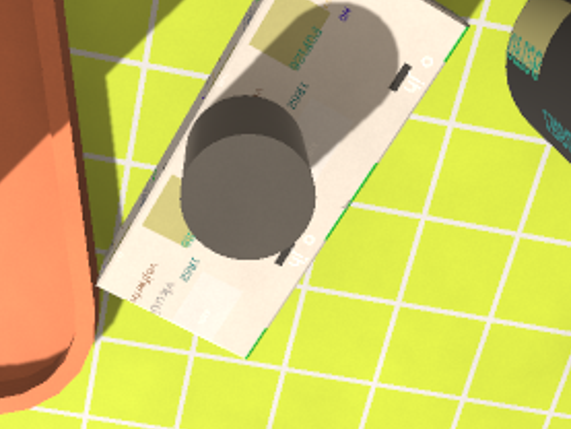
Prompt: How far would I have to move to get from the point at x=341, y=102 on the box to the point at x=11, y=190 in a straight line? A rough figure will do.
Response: It's about 0.1 m.

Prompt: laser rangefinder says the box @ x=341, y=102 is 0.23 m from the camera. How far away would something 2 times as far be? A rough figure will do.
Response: Going by the figure you gave, it's 0.46 m.

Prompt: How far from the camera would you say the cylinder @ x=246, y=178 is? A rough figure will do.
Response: 0.2 m.

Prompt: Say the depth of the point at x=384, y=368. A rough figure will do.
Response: The depth is 0.29 m.

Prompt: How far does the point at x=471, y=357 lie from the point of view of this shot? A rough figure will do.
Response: That's 0.29 m.

